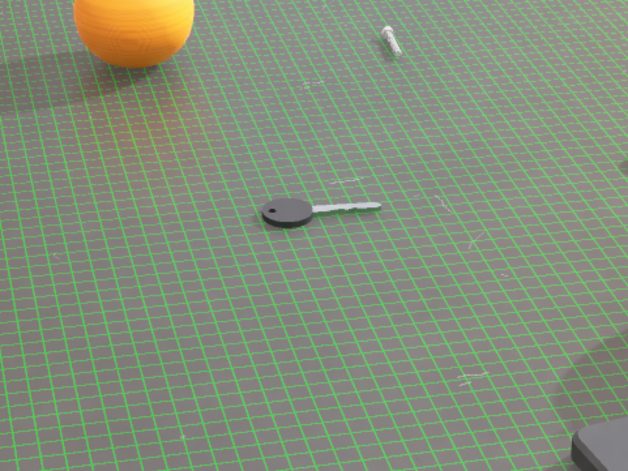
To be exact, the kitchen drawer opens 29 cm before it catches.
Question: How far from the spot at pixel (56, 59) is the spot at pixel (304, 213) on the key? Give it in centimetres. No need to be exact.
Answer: 23 cm

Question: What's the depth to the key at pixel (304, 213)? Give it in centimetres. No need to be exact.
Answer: 90 cm

